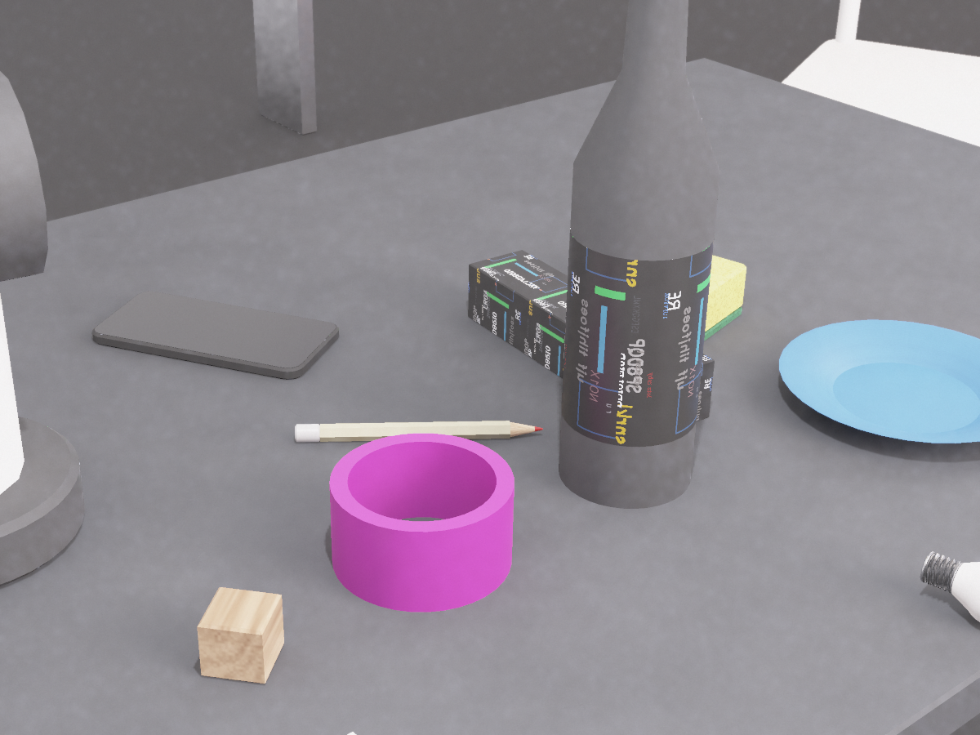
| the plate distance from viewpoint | 98 centimeters |
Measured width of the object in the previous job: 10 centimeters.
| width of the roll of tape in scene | 9.1 centimeters |
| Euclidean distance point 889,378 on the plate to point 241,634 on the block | 47.9 centimeters |
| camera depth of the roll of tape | 74.2 centimeters |
